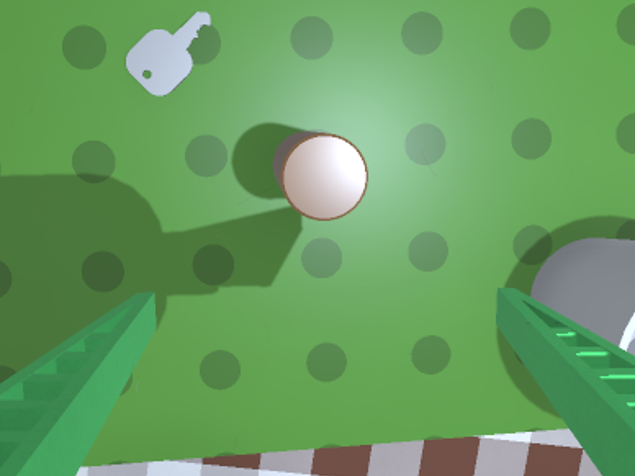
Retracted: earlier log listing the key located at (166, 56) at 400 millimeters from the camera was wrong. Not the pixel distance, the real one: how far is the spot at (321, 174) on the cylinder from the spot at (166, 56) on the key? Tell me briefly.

Somewhere around 109 millimeters.

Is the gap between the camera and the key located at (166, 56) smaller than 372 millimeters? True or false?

True.

